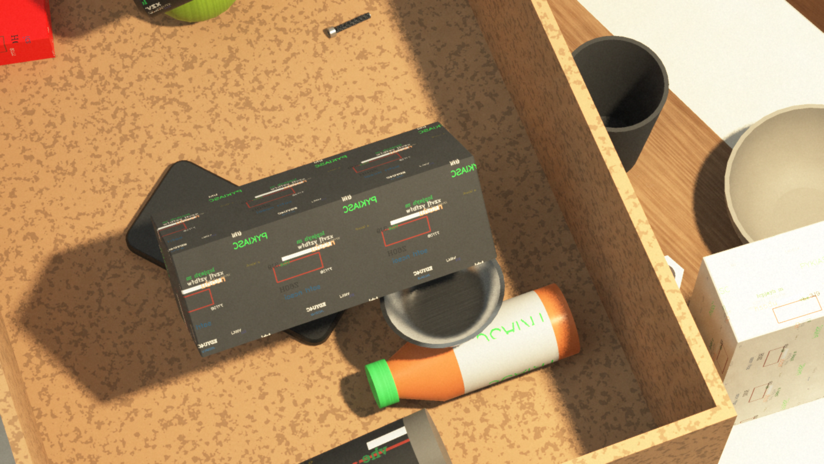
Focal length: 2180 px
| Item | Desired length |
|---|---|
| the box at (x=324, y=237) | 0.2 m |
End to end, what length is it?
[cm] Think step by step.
Distance from the camera ~ 135.2 cm
Edges: (172, 287), (480, 187)
Span in the image = sqrt((480 - 172)**2 + (287 - 187)**2) = 324 px
Real span = distance from the camera * span in the image / focal length = 135.2 * 324 / 2180 = 20.1 cm
